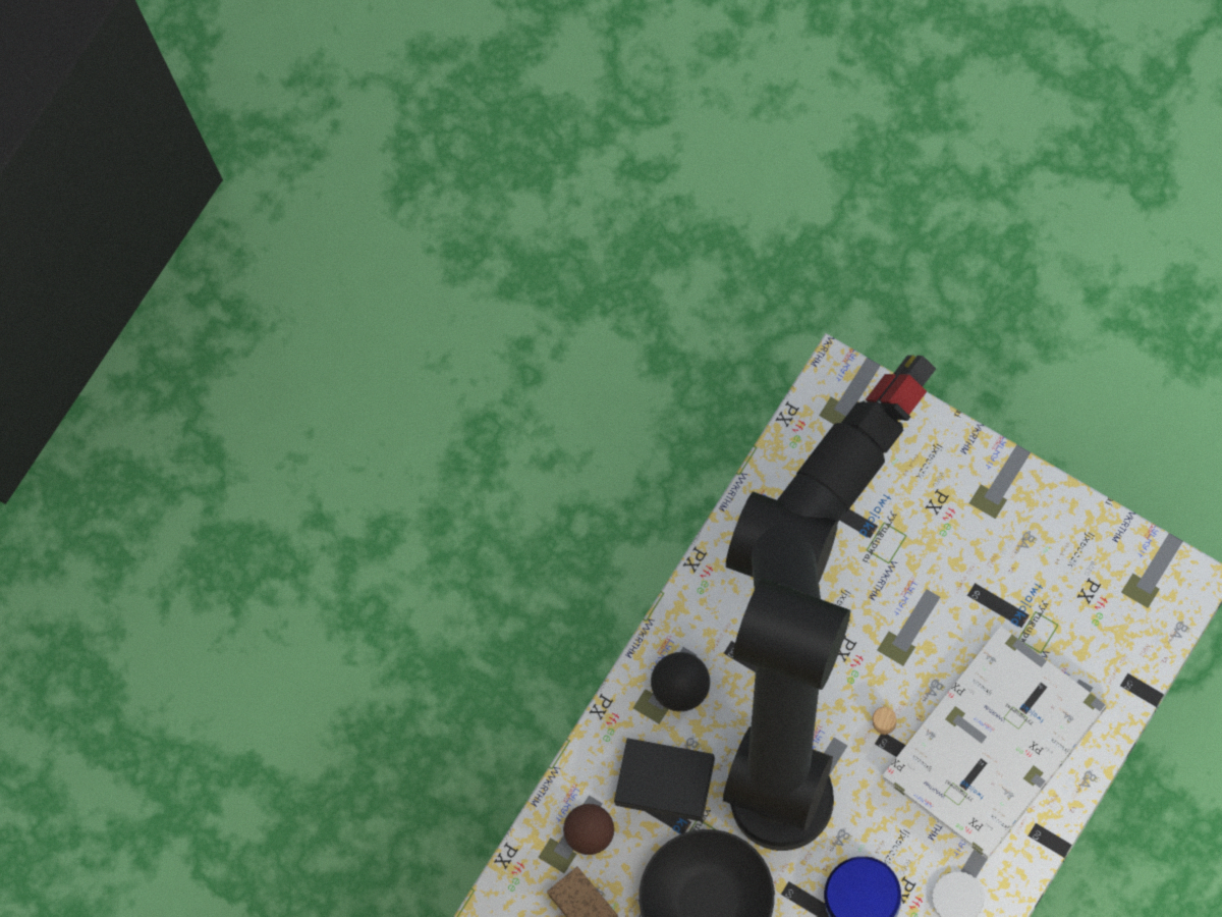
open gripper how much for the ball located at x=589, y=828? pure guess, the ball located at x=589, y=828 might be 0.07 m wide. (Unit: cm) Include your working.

Distance ≈ 527.6 cm
Edge pixels: (563, 829), (613, 829)
Size in pixels = 613 - 563 = 50 px
Focal length ≈ 4780 px
Physical size = distance · size in pixels / focal length = 527.6 · 50 / 4780 = 5.5 cm
